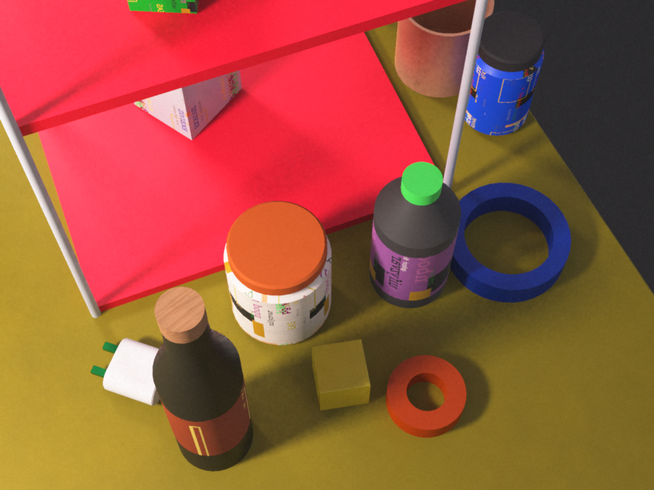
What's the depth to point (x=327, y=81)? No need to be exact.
98 centimetres
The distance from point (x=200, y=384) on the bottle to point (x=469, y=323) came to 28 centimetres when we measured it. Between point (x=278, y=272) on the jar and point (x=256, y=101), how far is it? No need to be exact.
25 centimetres
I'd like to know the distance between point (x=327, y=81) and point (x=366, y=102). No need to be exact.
4 centimetres
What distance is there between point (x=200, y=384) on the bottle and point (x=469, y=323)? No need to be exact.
28 centimetres
